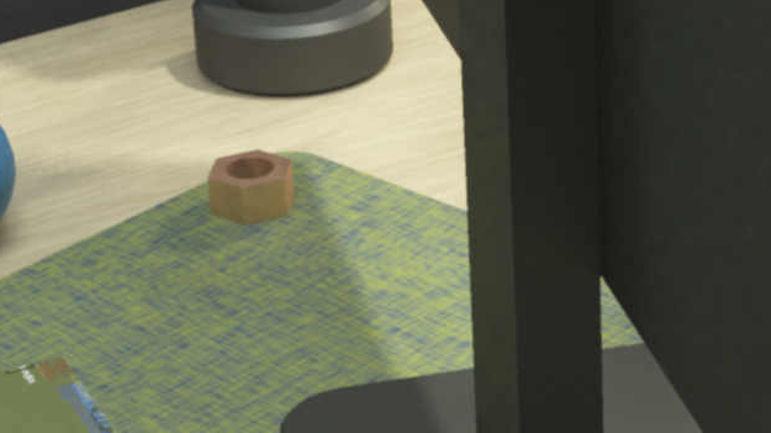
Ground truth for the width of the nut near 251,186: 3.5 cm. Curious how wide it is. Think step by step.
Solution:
Actual size ~ 3.5 cm, as given
No estimate is needed, so the answer is 3.5 cm.
